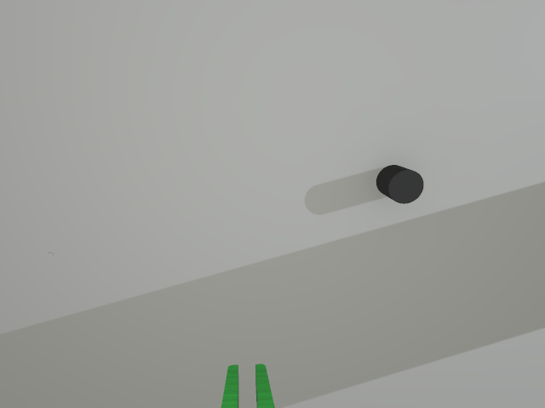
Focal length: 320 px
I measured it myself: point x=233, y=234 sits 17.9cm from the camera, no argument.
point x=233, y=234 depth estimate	17.9cm
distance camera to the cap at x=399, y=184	16cm
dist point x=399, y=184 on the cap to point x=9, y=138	20.2cm
